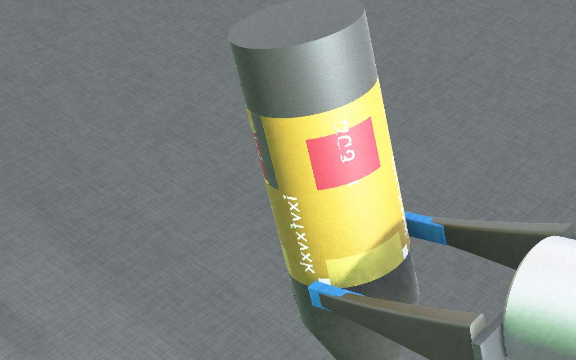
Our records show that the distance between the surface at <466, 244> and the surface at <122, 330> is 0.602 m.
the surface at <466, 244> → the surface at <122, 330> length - 0.602 m
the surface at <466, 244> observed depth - 0.702 m
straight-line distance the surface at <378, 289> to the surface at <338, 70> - 0.151 m
